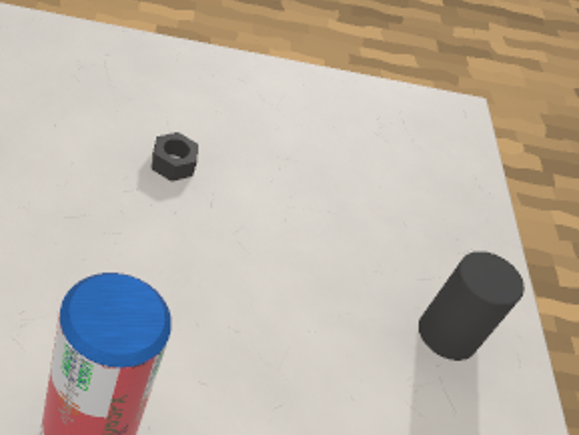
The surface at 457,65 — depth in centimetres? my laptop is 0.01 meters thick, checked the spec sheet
Around 205.6 cm.
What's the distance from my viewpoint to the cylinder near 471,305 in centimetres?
Around 57.7 cm.
